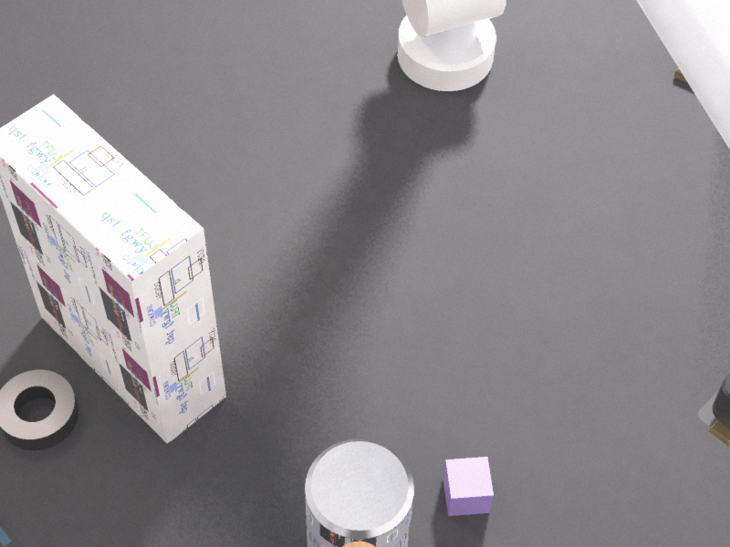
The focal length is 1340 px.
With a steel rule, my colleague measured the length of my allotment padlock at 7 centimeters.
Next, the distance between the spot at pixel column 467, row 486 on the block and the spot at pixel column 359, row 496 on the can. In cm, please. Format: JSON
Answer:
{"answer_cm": 12.2}
